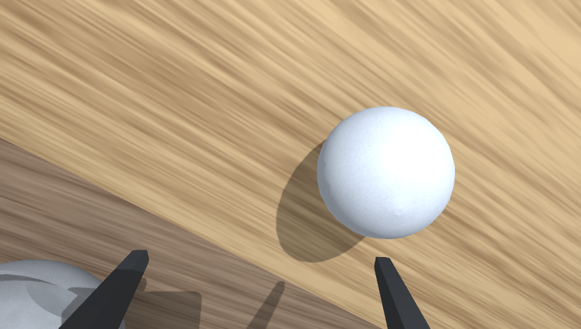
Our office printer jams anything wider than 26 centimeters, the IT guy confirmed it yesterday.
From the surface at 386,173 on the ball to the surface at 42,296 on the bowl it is 25 centimeters.
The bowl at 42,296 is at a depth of 22.5 centimeters.
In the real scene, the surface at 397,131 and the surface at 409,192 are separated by 2.2 centimeters, point to point.
